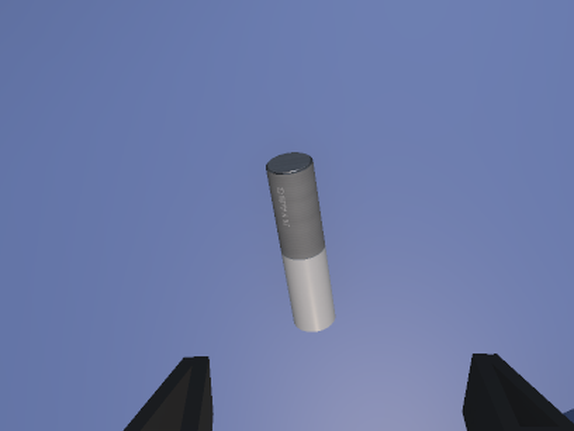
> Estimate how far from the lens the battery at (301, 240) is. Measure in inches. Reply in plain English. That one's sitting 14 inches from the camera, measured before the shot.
It's 14 inches, as stated.
